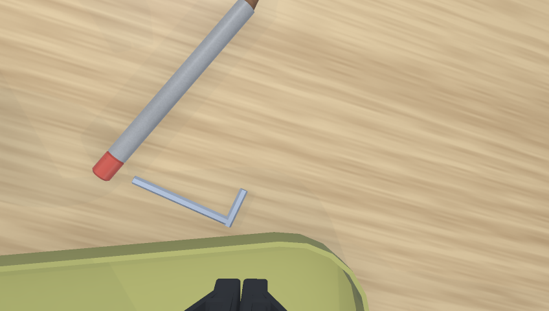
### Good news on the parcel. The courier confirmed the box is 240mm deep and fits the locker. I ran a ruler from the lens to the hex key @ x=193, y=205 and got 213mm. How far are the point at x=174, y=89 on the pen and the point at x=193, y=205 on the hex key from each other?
60mm

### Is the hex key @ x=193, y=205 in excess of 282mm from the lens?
No.

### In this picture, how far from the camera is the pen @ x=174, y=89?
The depth is 202mm.

